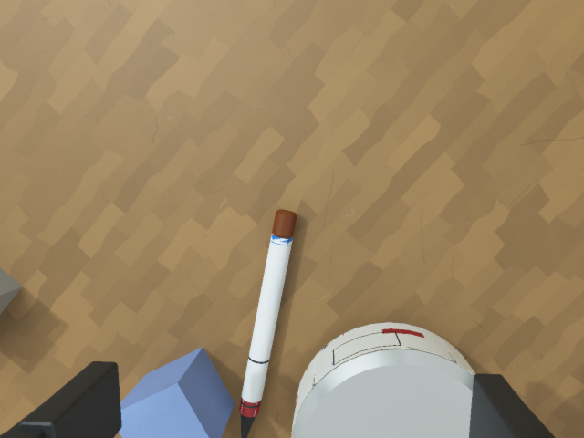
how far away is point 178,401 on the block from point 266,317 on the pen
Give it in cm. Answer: 4.7 cm
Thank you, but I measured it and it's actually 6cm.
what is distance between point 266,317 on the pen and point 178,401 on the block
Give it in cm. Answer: 6 cm
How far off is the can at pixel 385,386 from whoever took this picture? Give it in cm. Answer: 18.5 cm
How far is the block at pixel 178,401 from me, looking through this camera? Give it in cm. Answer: 20 cm
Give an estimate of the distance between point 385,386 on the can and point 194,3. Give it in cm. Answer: 22 cm
